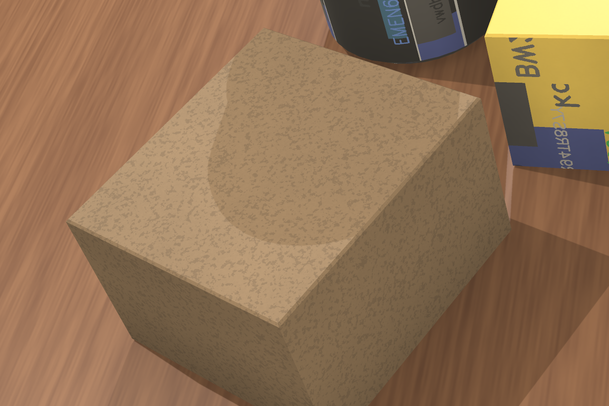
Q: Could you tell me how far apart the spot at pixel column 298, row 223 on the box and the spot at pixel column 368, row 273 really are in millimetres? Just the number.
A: 25
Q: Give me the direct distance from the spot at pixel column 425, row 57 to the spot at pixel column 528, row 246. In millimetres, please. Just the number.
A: 103
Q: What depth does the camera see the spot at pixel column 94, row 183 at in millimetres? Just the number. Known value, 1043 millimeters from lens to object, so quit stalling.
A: 1043
